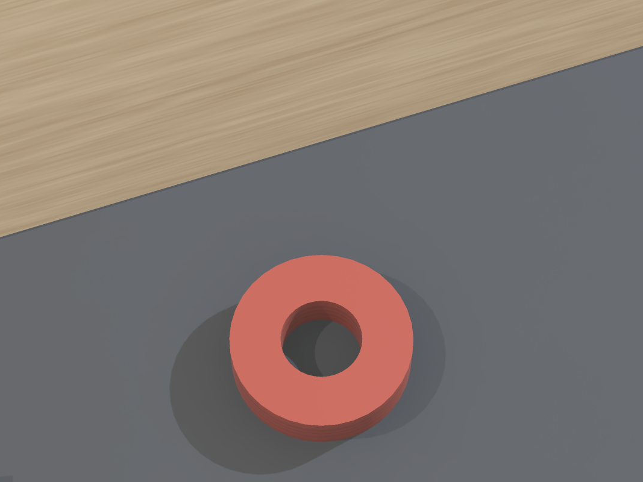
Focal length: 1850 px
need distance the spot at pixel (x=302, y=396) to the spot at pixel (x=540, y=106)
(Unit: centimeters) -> About 17.2 cm.
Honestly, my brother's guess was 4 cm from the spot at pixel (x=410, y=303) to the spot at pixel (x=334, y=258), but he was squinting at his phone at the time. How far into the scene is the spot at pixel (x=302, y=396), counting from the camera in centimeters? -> Around 71.1 cm.
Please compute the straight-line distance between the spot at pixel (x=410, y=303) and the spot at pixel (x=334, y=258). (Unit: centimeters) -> Approximately 3.8 cm.
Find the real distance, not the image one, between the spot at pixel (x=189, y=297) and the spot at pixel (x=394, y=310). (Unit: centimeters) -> Around 8.5 cm, point to point.
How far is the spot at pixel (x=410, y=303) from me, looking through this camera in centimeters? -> I'd say 74.8 cm.
